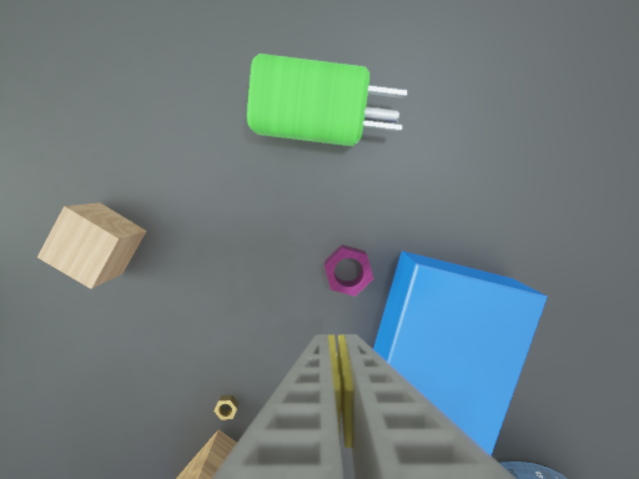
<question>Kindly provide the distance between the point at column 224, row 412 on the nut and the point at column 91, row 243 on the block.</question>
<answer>3.9in.</answer>
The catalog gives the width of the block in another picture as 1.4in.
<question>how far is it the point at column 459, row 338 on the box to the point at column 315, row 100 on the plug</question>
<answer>4.2in.</answer>
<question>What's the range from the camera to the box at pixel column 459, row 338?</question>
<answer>5.9in.</answer>
